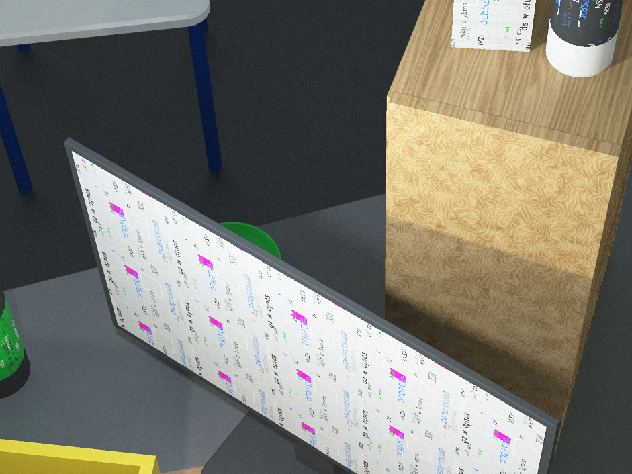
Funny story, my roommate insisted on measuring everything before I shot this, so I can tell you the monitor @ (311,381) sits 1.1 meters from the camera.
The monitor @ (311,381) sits 1.1 meters from the camera.
